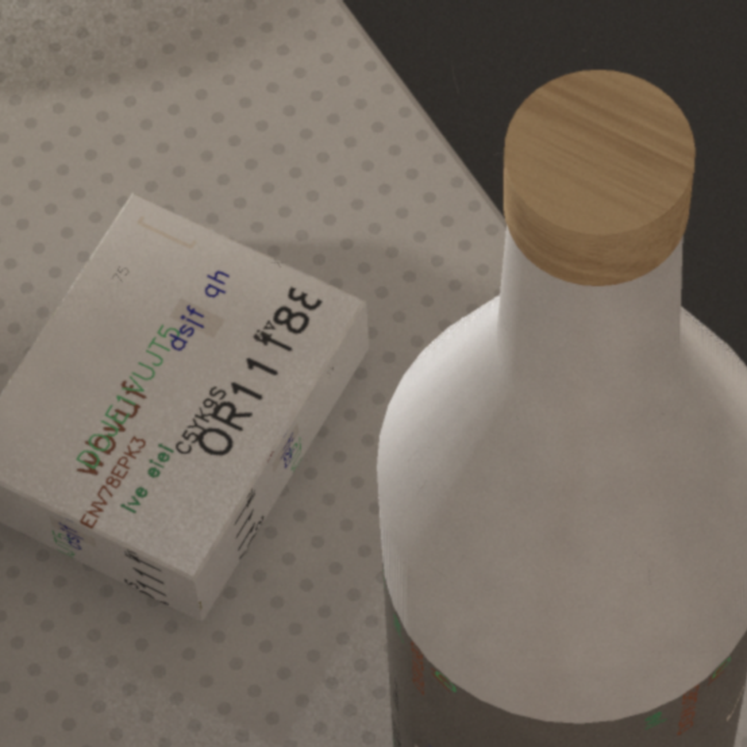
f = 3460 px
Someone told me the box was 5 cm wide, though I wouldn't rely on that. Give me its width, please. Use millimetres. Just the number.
70
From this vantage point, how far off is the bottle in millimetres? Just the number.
610
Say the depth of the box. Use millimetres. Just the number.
833
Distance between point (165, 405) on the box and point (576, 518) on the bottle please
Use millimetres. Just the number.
241
